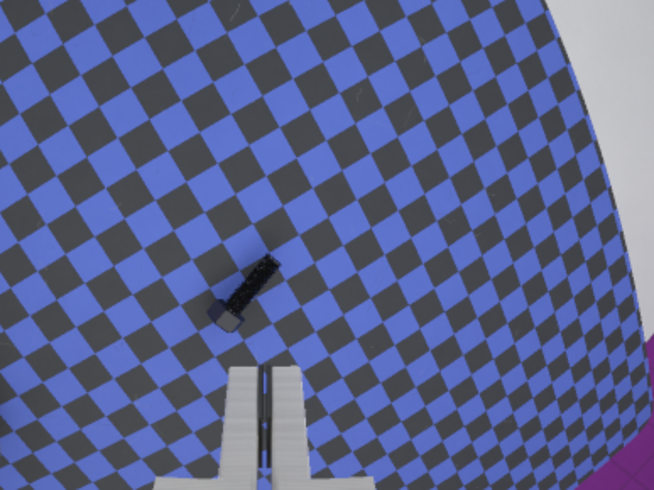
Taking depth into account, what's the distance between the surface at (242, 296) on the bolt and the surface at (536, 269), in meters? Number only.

0.143

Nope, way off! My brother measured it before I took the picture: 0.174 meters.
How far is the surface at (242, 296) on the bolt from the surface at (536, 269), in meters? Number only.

0.174

